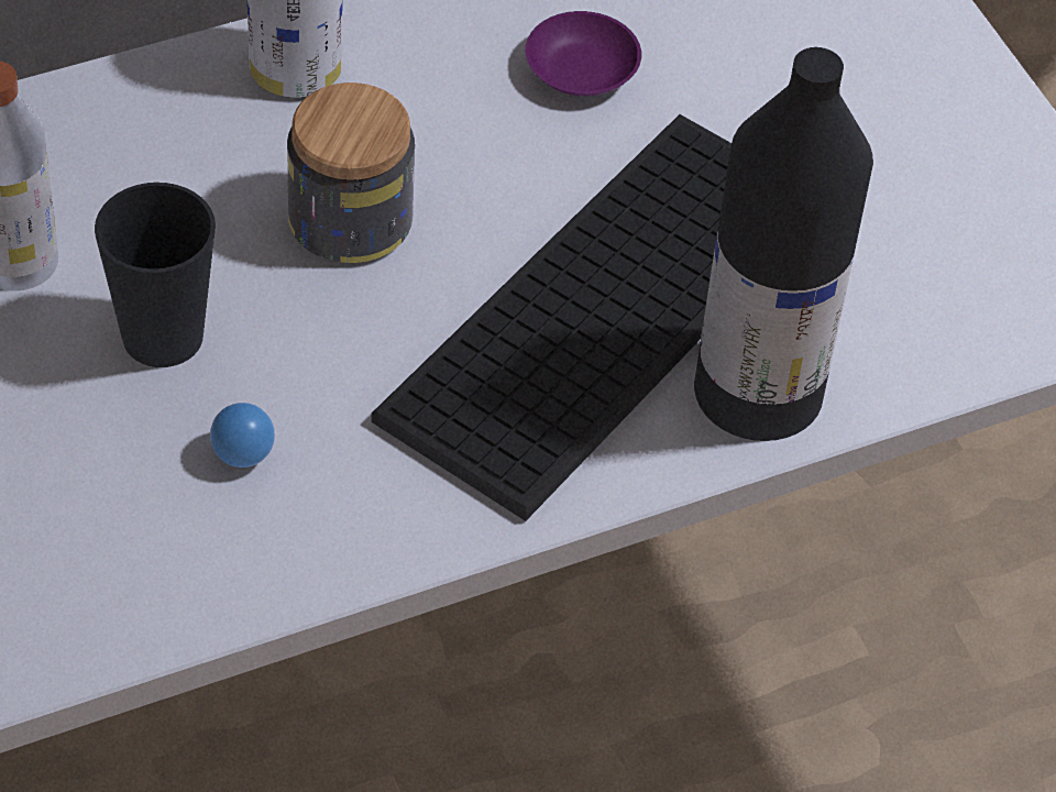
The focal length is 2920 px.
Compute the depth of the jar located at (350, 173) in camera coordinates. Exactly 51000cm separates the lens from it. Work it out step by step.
51000cm can't be right, so I'll go by the picture.
True span: about 12.4 cm
Edge pixels: (350, 83), (350, 262)
Span in the image = 262 - 83 = 179 px
Depth = focal length * true span / span in the image = 2920 * 12.4 / 179 = 202.3 cm
